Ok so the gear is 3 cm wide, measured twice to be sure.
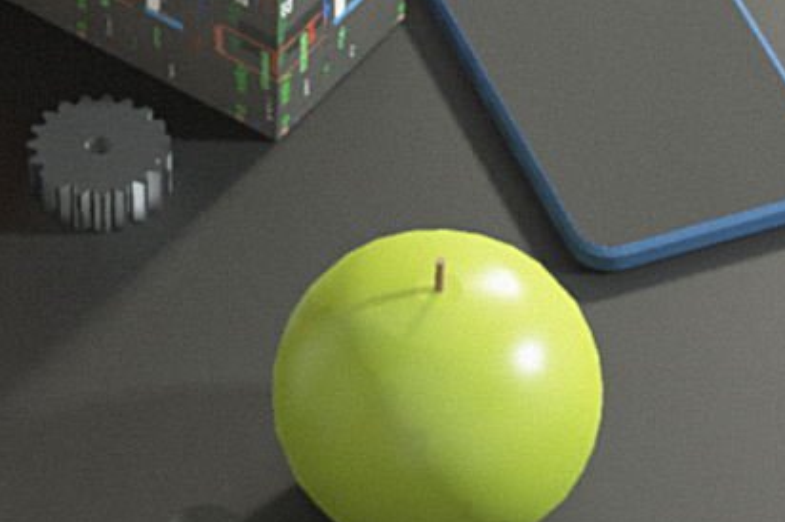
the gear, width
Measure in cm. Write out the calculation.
True span ≈ 3.0 cm (your figure)
So the width is 3.0 cm.
